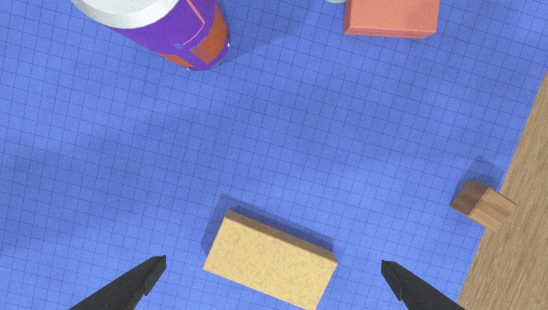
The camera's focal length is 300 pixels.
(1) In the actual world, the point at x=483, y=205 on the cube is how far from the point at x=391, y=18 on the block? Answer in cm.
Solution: 16.3 centimeters.
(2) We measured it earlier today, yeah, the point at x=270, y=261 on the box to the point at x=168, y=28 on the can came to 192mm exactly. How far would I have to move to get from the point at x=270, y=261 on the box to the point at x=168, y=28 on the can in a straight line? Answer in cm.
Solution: 19.2 centimeters.
